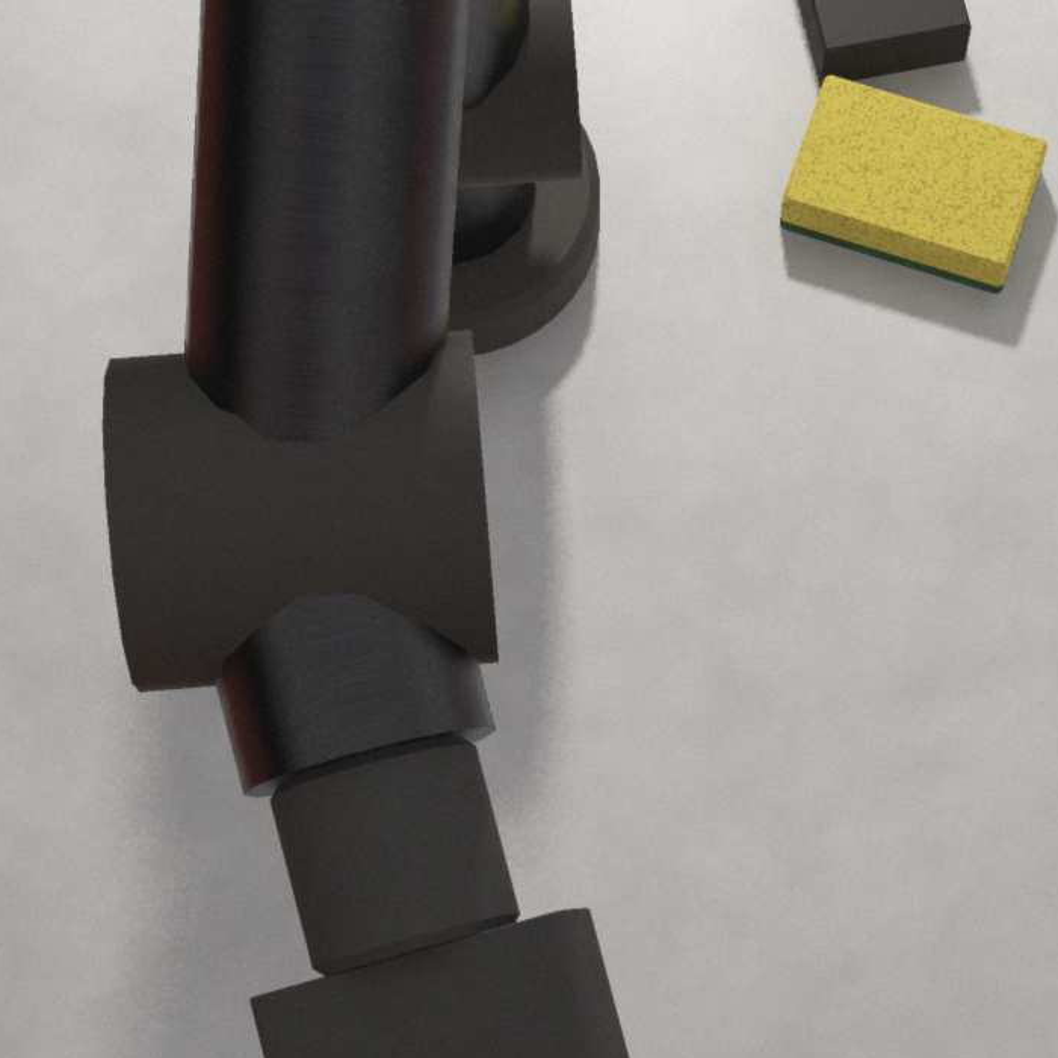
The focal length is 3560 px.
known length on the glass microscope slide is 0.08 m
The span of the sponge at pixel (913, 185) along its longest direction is 0.09 m.
